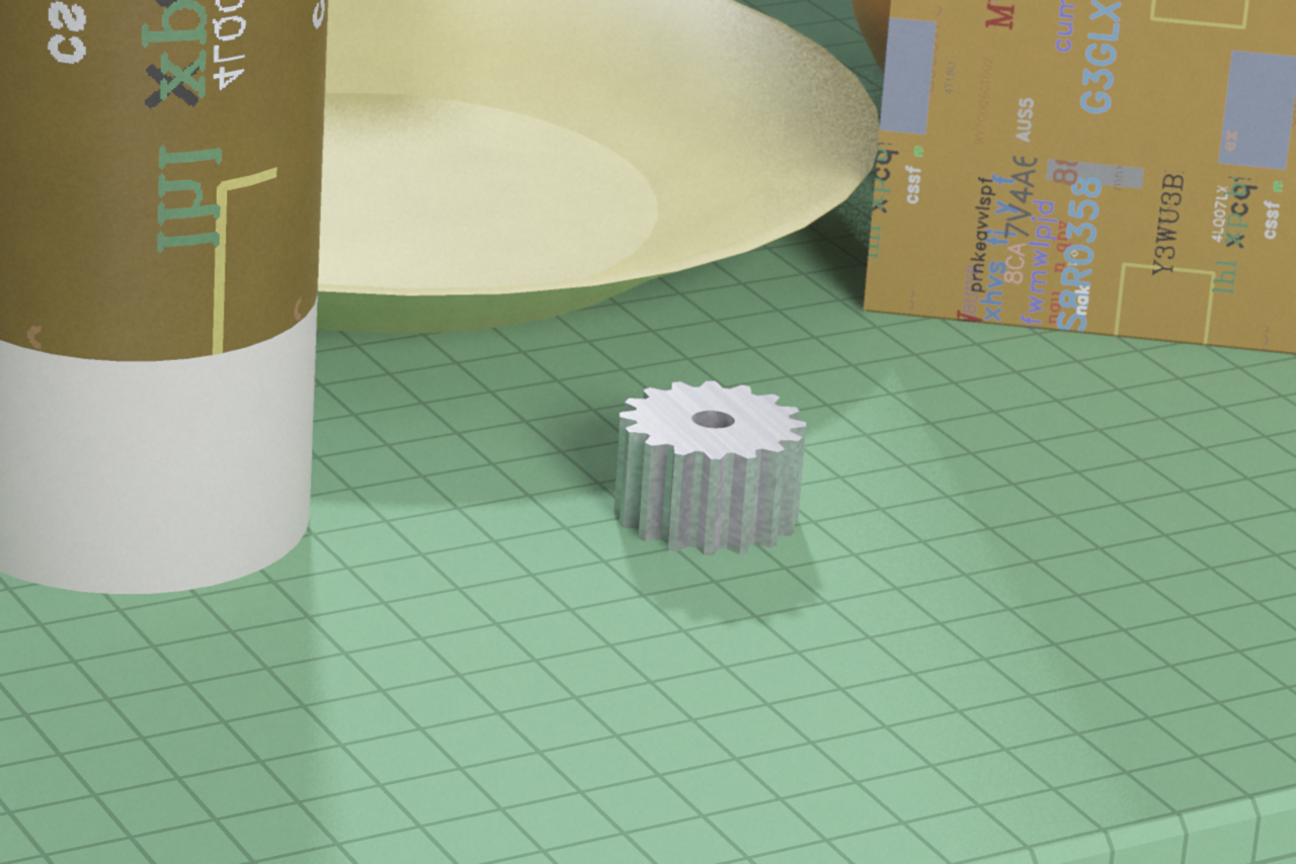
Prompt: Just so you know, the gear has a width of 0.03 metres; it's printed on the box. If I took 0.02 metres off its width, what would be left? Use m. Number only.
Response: 0.01

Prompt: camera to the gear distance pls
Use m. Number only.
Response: 0.751

